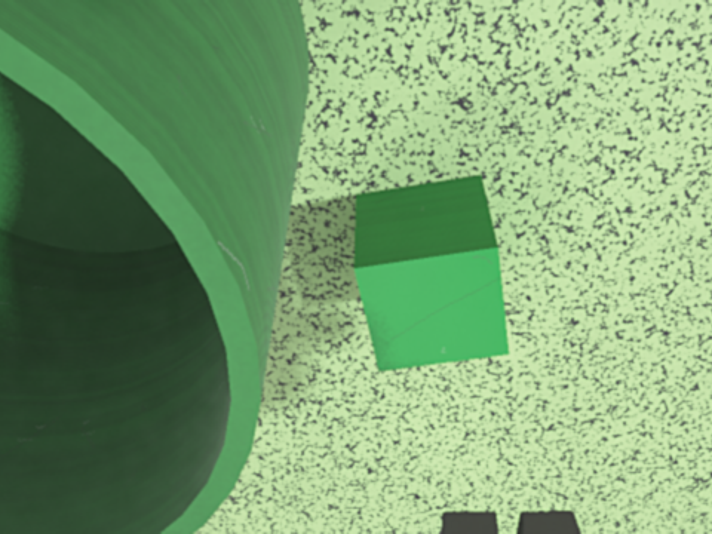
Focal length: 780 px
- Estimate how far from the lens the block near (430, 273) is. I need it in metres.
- roughly 0.14 metres
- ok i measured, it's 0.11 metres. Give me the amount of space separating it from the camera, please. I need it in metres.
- 0.11 metres
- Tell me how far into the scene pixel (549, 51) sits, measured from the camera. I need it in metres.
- roughly 0.11 metres
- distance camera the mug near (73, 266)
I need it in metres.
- roughly 0.13 metres
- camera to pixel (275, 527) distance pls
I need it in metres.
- roughly 0.18 metres
